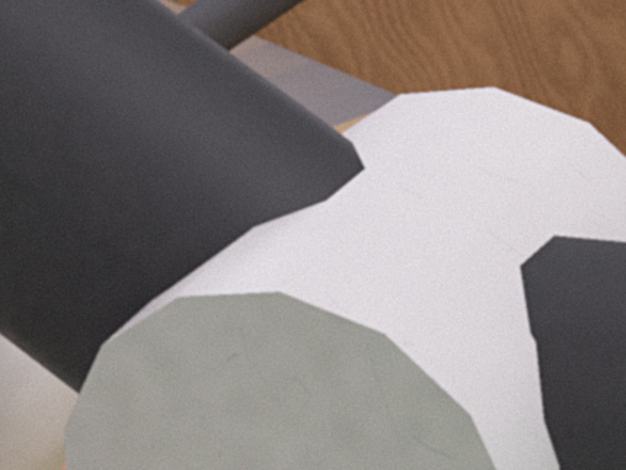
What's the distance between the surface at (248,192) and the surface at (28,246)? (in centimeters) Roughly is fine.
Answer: 5 cm
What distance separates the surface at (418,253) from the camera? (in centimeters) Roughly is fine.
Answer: 77 cm
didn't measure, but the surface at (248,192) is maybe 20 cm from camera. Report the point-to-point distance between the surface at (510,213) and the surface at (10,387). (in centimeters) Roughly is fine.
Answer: 17 cm
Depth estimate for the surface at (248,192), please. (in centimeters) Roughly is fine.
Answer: 79 cm
